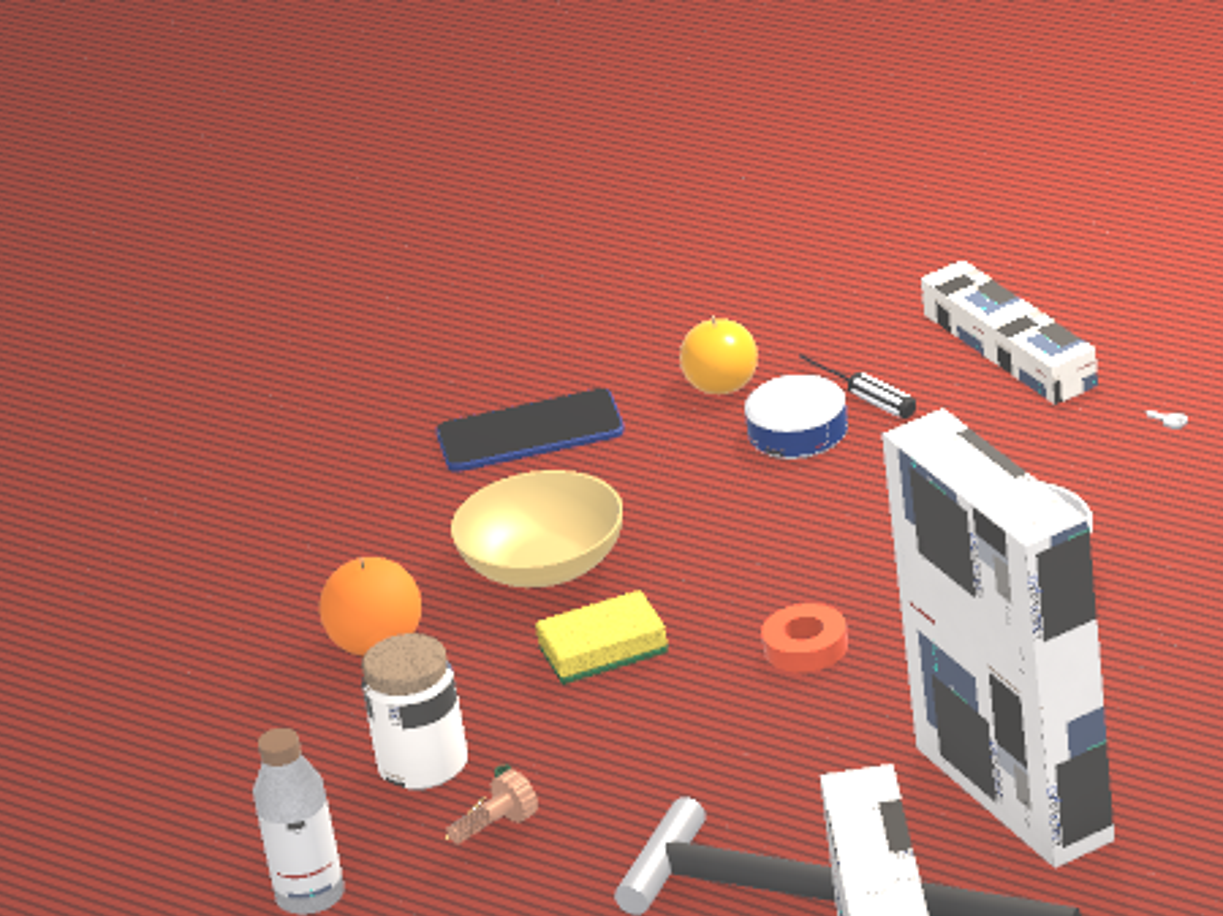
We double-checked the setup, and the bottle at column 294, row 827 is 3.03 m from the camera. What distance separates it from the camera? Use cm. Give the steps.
Depth ≈ 303.0 cm, as given
There's nothing to calculate: the depth is 303.0 cm.
